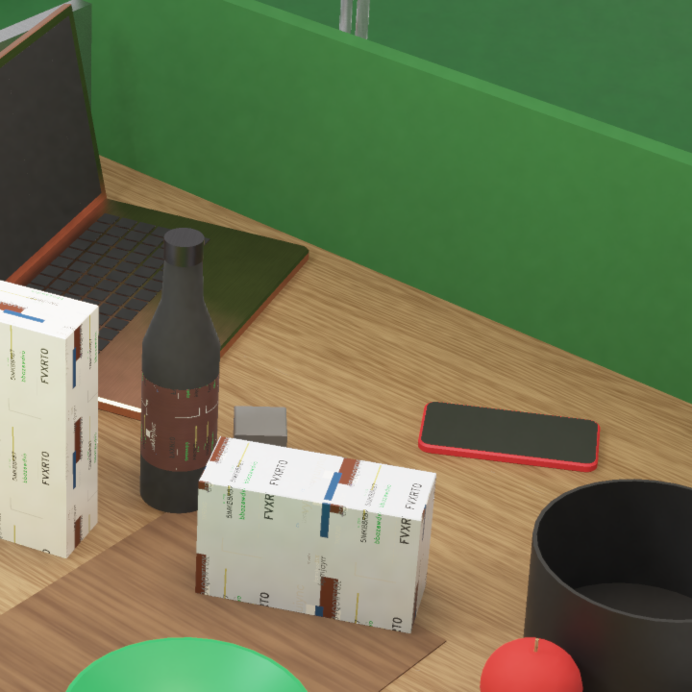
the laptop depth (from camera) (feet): 7
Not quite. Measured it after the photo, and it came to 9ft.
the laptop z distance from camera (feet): 9
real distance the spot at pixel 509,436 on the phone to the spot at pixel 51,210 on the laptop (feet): 2
